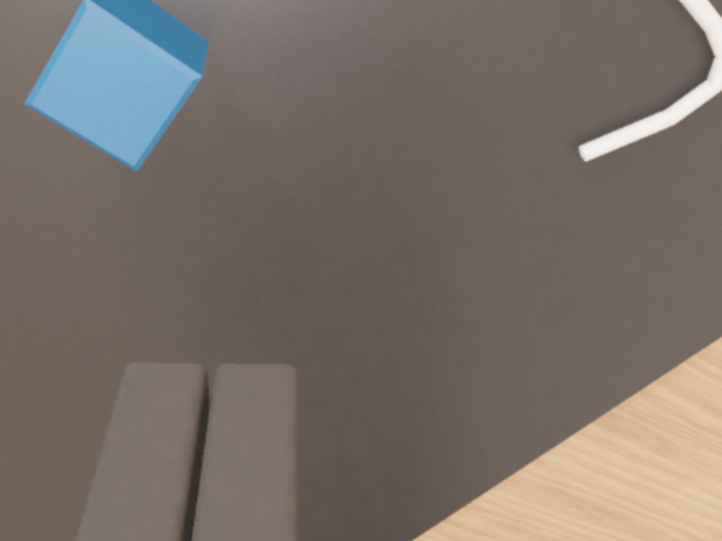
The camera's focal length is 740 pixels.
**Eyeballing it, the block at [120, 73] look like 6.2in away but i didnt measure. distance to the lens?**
Roughly 5.2in from the viewpoint.

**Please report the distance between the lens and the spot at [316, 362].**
Looks like 8.1in.

